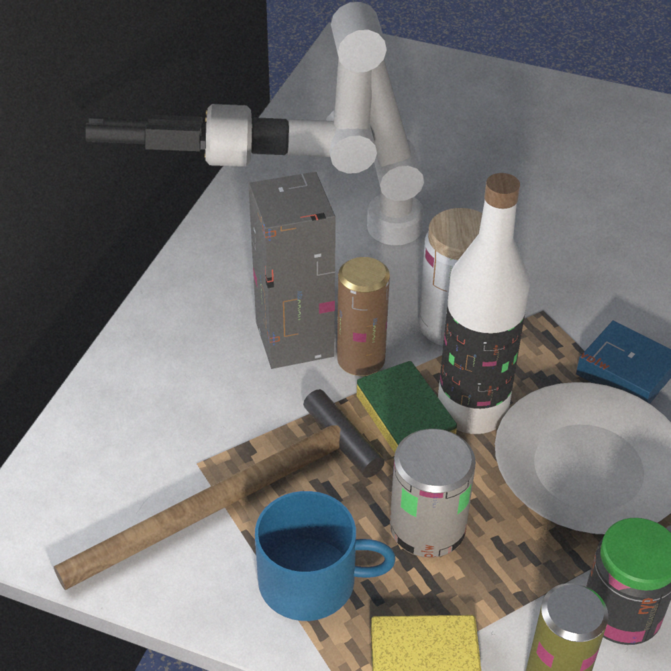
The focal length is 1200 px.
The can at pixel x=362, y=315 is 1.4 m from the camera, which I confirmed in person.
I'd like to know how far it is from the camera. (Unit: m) 1.4 m
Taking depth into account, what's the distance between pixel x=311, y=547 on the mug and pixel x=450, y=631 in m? 0.185 m
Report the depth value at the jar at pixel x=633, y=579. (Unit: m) 1.143 m
